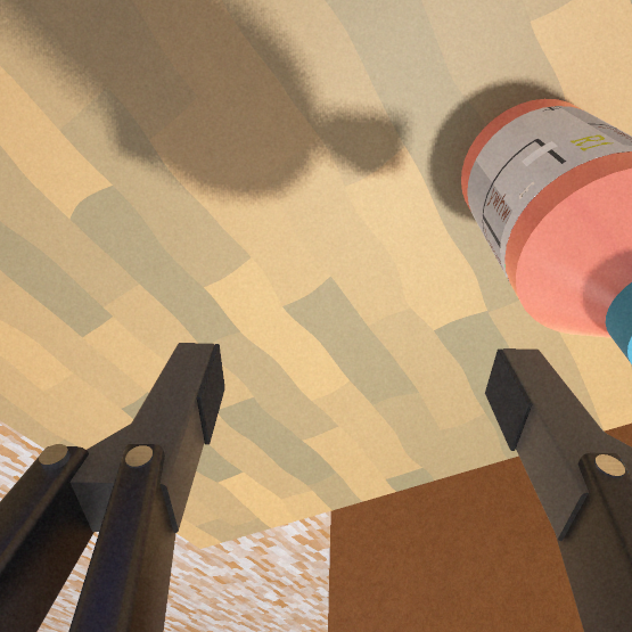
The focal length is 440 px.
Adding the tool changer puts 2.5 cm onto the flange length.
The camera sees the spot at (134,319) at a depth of 29.5 cm.
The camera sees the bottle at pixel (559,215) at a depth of 13.9 cm.
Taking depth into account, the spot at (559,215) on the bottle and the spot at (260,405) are 25.5 cm apart.
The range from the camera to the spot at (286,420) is 34.9 cm.
